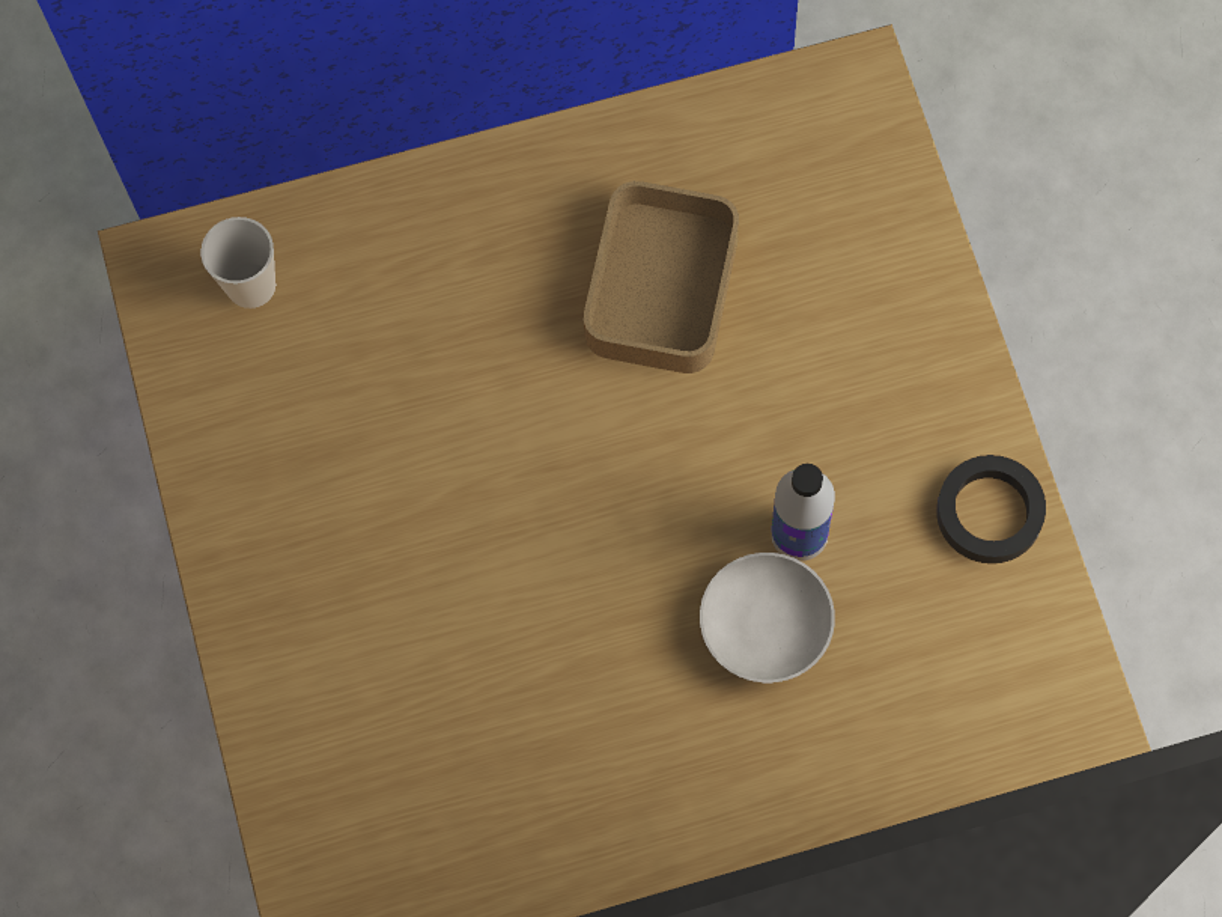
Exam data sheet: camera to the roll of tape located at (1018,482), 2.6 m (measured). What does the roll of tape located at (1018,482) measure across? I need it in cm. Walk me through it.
Depth = 260.0 cm (from the question)
Opposite edges: (941, 488), (1039, 530)
Size in the image = sqrt((1039 - 941)^2 + (530 - 488)^2) = 107 px
Focal length ≈ 2570 px
Physical size = depth * size in the image / focal length = 260.0 * 107 / 2570 = 10.8 cm
